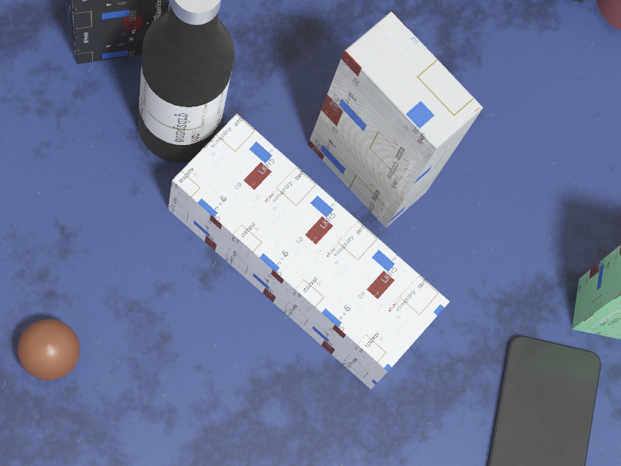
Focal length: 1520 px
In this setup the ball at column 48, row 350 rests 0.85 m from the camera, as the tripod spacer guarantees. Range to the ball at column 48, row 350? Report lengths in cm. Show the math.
Distance = 85.0 cm, as given
Answer: 85.0 cm
